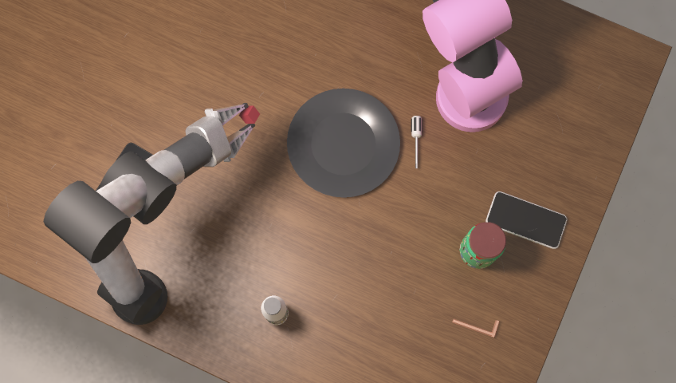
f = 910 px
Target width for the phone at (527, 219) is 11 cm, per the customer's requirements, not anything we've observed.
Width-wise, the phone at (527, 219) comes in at 7 cm.
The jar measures 7 cm across.
